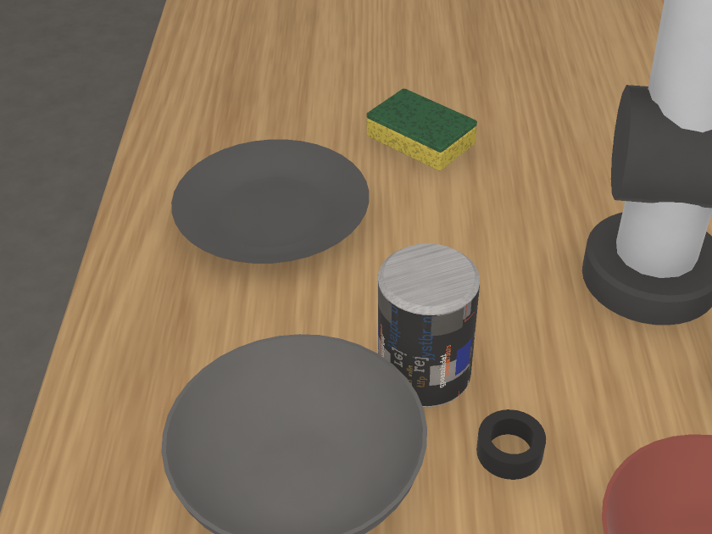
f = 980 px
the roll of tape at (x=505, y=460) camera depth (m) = 0.7
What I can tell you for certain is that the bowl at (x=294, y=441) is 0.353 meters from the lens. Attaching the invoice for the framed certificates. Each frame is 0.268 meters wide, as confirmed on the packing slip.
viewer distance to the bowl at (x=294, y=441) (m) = 0.353
